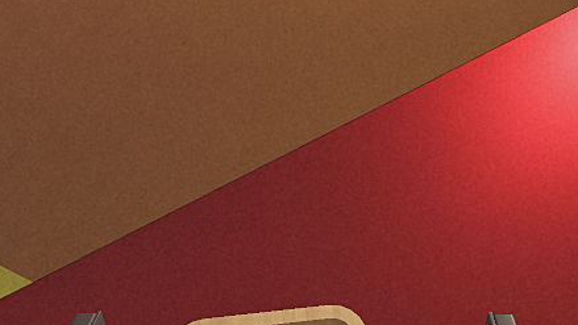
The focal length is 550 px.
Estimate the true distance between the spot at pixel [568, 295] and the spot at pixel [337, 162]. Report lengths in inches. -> 7.4 inches
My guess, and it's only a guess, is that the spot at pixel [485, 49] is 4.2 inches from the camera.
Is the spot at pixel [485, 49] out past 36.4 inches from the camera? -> yep
